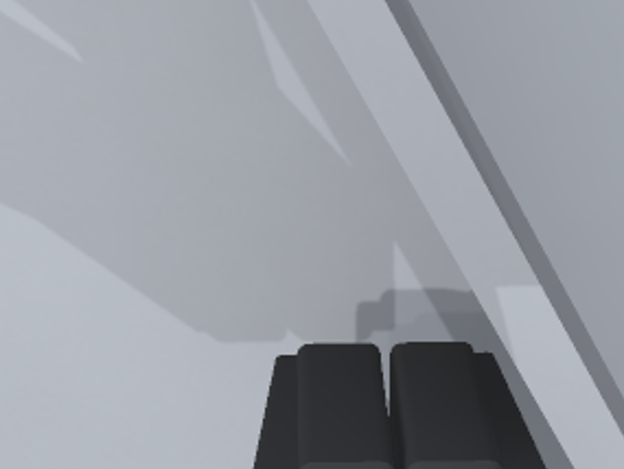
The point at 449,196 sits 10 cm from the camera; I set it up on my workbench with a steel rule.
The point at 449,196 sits 10 cm from the camera.
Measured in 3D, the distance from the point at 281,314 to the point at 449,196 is 4 cm.
